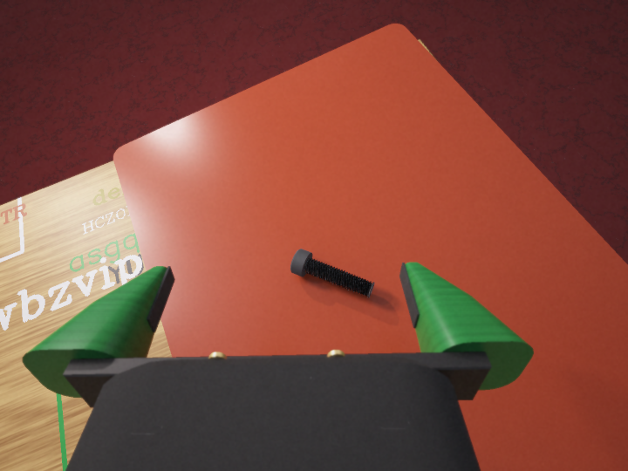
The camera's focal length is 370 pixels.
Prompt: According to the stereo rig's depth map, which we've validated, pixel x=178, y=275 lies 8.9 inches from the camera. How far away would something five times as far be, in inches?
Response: 44.5 inches

